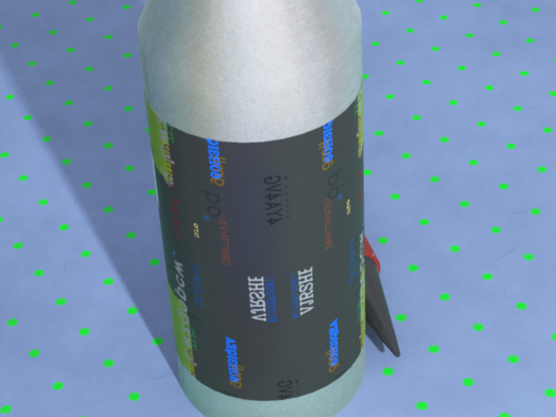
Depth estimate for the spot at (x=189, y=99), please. 37.9 centimeters.
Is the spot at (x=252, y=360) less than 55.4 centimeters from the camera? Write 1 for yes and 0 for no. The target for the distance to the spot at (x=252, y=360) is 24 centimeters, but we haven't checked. 1.
